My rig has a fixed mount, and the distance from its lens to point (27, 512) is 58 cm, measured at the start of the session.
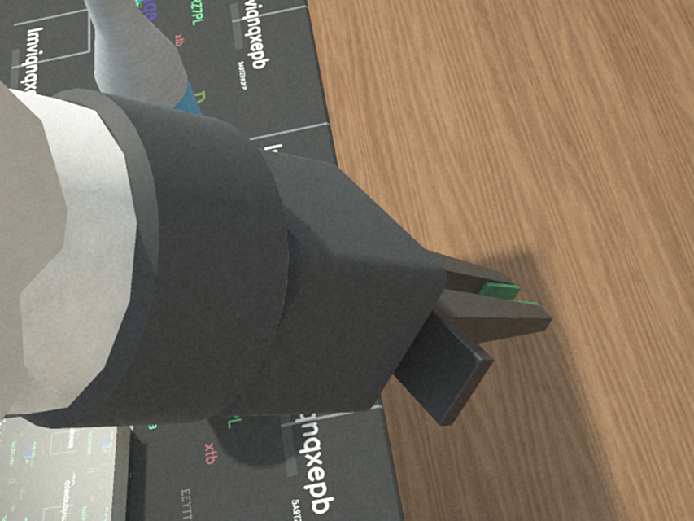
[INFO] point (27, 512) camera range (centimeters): 58
